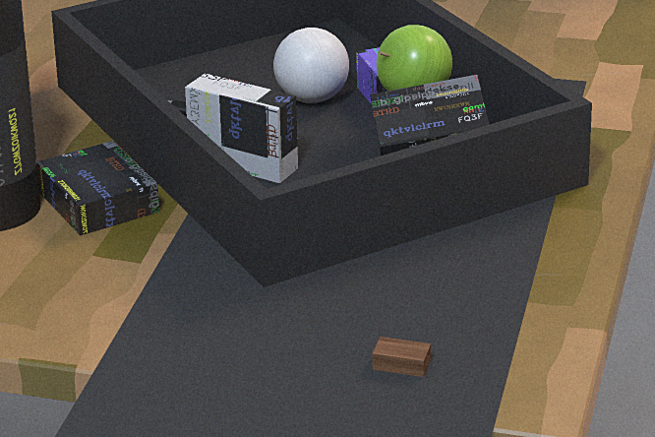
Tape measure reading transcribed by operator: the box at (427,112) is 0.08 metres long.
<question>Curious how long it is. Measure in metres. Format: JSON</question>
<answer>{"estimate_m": 0.08}</answer>
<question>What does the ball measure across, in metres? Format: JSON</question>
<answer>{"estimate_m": 0.06}</answer>
